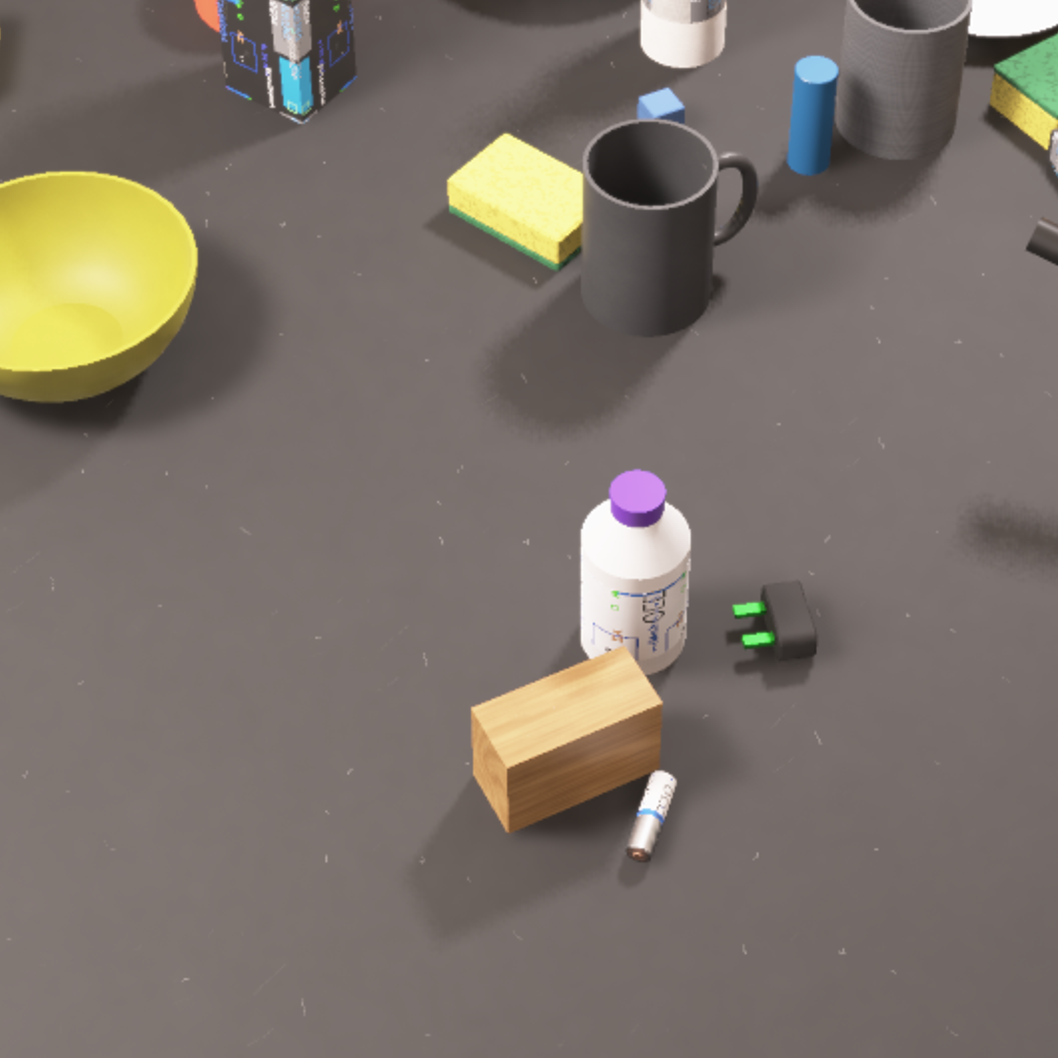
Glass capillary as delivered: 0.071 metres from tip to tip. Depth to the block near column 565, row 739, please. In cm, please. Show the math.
Real size ≈ 10.8 cm
Edges: (475, 777), (657, 699)
Size in pixels = √((657 − 475)² + (777 − 699)²) = 198 px
Focal length ≈ 2640 px
Distance = focal length × real size / size in pixels = 2640 × 10.8 / 198 = 144.0 cm
